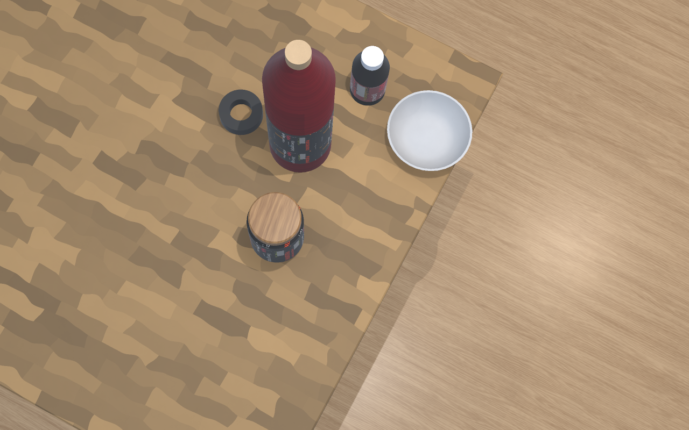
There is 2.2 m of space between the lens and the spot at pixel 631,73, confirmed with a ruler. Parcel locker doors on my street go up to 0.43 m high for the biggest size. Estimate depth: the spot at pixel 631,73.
2.2 m

